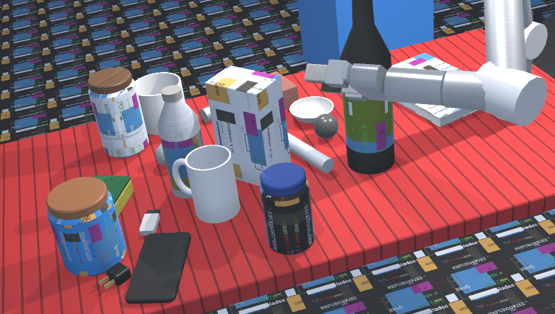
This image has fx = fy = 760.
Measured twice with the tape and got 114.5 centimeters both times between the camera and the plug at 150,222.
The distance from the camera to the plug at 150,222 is 114.5 centimeters.
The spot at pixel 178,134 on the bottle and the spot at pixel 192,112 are 4.3 centimeters apart.
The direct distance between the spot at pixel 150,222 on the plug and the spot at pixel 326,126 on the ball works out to 33.8 centimeters.
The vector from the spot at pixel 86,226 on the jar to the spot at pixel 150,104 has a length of 37.8 centimeters.
